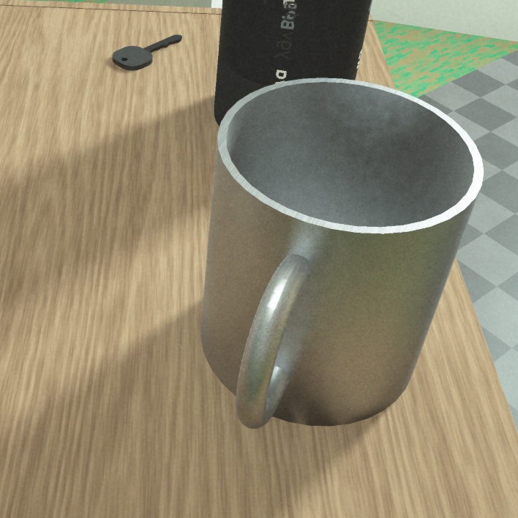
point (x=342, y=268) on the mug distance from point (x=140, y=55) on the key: 11.5 inches
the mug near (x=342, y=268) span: 5.2 inches
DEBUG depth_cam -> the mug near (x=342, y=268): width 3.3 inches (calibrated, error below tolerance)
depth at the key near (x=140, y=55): 20 inches
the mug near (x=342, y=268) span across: 3.3 inches
